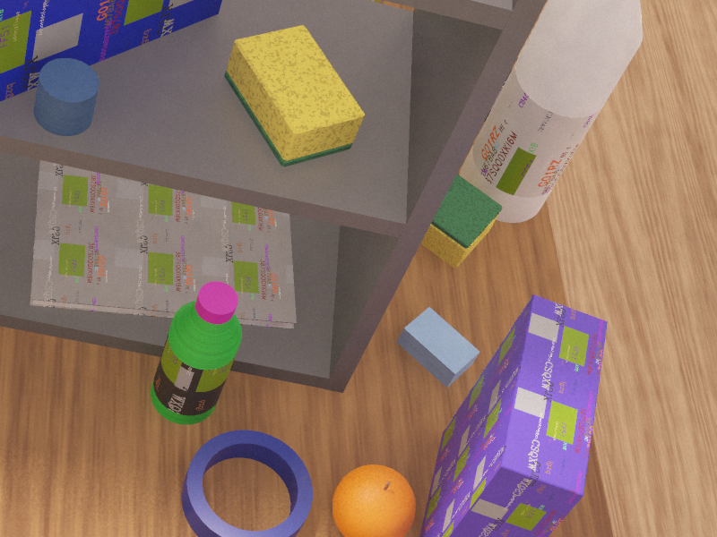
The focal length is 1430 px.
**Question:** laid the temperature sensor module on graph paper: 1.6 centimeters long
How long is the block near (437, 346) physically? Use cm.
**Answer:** 6.4

